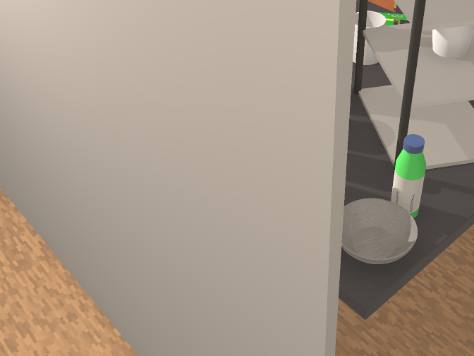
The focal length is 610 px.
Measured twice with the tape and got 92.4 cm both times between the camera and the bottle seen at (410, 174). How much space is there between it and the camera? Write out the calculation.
Distance: about 92.4 cm (as stated)
So the depth is 92.4 cm.
